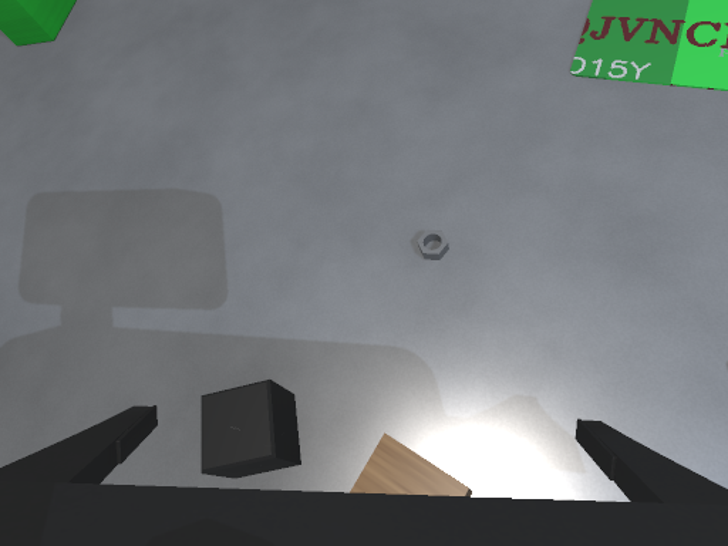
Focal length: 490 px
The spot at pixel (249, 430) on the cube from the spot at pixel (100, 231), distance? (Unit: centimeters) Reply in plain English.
The straight-line distance between the spot at pixel (249, 430) on the cube and the spot at pixel (100, 231) is 13.6 cm.
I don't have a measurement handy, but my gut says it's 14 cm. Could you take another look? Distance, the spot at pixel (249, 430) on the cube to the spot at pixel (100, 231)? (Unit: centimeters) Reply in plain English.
In the real scene, the spot at pixel (249, 430) on the cube and the spot at pixel (100, 231) are separated by 13.6 cm, point to point.
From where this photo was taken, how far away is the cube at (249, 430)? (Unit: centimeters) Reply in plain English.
The depth of the cube at (249, 430) is 14 cm.
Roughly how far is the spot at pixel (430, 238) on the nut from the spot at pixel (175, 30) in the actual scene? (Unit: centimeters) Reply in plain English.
A straight line from the spot at pixel (430, 238) on the nut to the spot at pixel (175, 30) would be 20.9 cm long.
